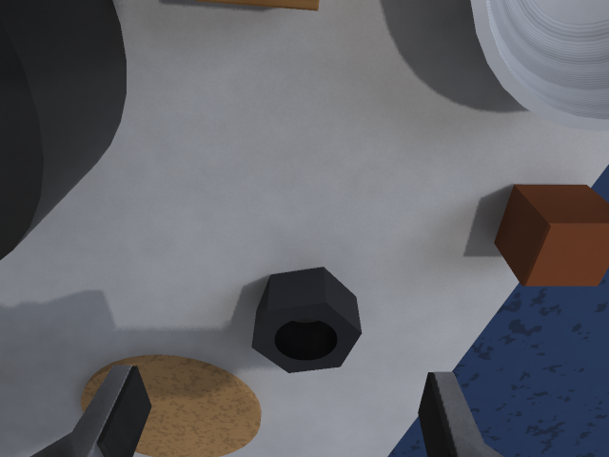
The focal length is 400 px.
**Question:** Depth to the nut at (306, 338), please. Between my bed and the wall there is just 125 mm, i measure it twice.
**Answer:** Maybe 175 mm.

